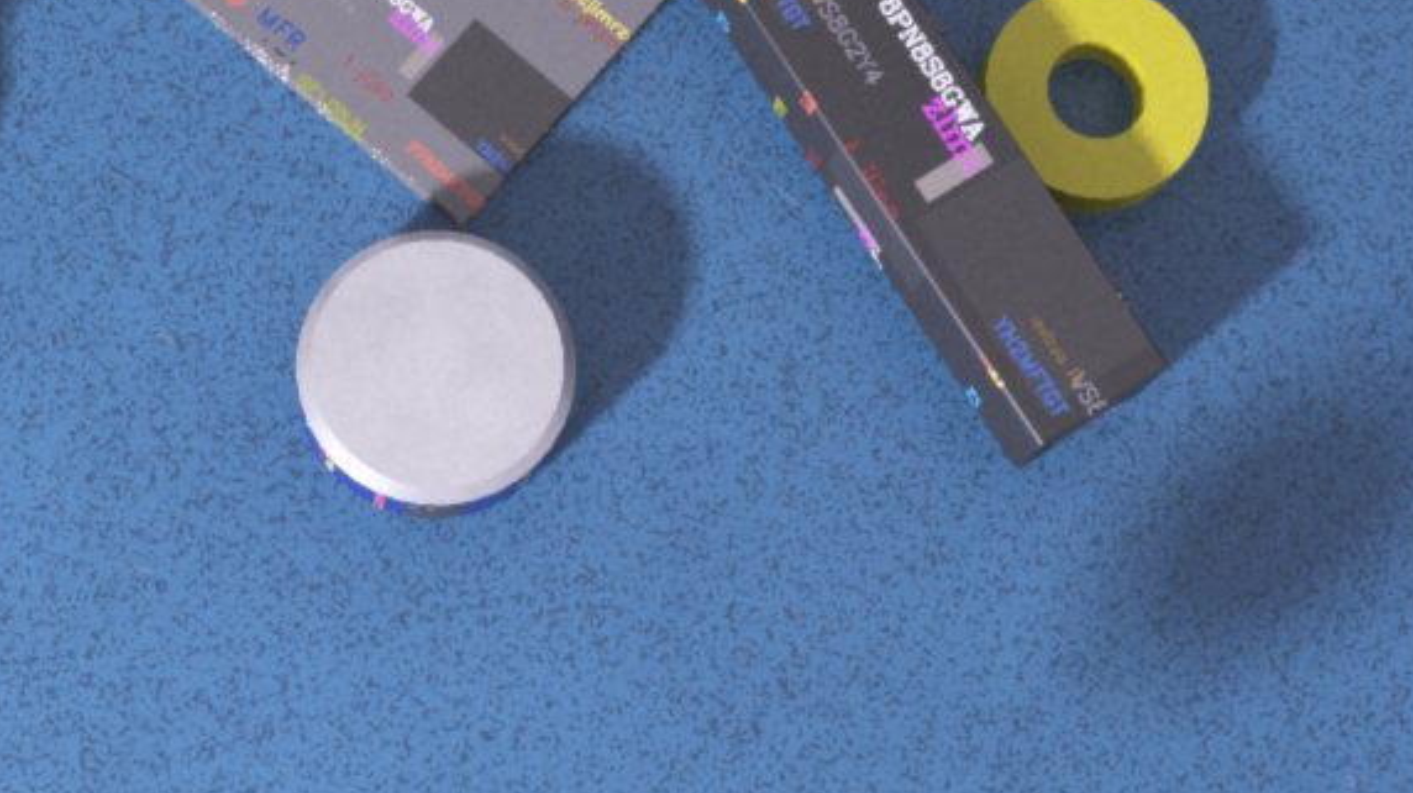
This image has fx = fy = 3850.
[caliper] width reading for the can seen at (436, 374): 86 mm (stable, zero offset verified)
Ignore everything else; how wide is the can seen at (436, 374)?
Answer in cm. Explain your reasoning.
Real size ≈ 8.6 cm (as stated)
No estimate is needed, so the answer is 8.6 cm.
